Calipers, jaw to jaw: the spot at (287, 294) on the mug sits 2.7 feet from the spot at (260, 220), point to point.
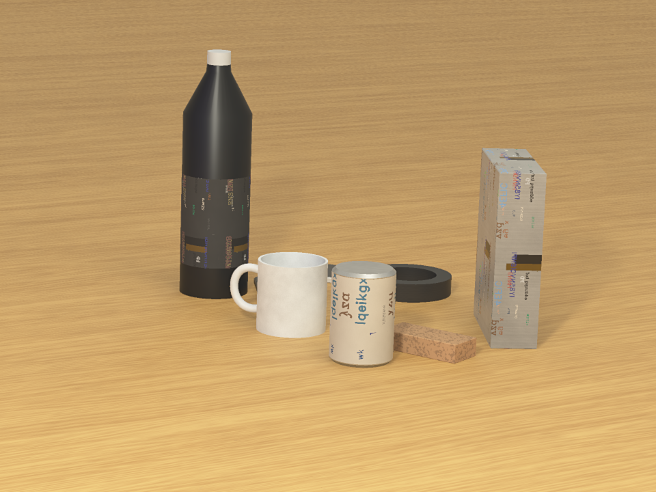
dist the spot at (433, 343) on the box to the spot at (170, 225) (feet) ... 3.1
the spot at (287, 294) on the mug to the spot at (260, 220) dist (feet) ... 2.7
